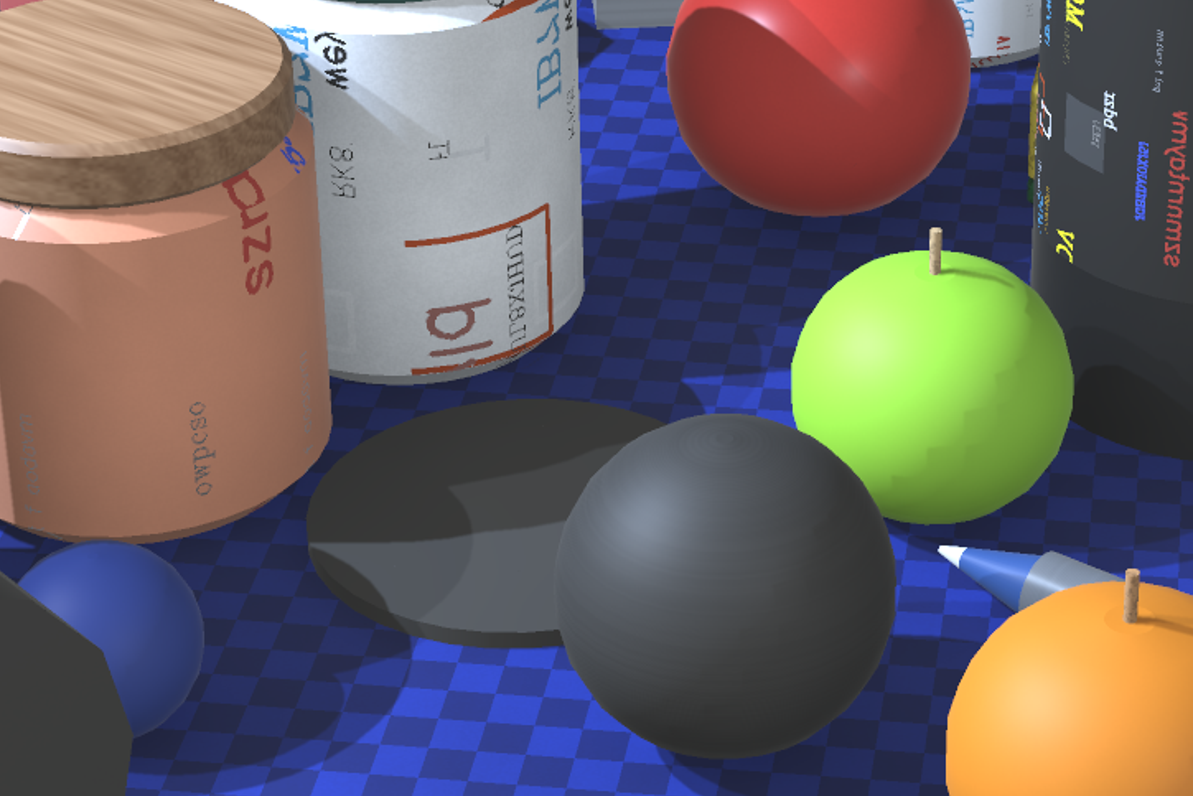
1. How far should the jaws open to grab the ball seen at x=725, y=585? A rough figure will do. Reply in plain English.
The true width of the ball seen at x=725, y=585 is 0.06 metres.
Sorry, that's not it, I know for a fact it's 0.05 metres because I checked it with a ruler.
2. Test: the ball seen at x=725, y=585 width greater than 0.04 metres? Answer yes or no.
yes
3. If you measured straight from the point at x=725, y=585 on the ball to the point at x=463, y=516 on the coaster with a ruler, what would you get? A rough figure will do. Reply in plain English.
The point at x=725, y=585 on the ball and the point at x=463, y=516 on the coaster are 0.1 metres apart.
